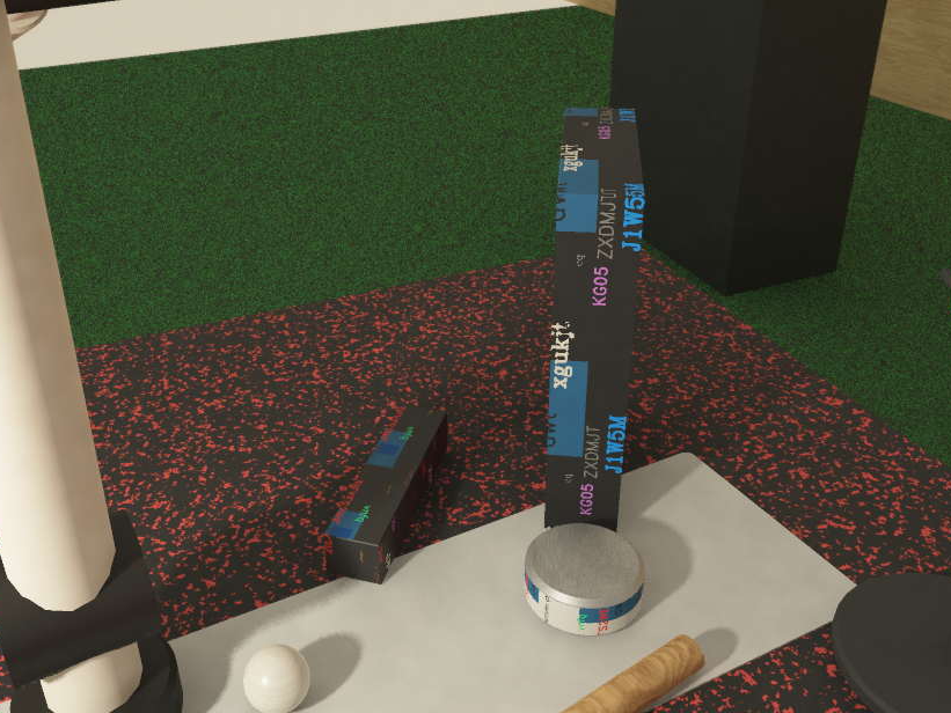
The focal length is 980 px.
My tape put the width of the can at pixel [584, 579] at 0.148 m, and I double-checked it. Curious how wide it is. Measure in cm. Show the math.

Actual span = 14.8 cm (from the question)
Answer: 14.8 cm
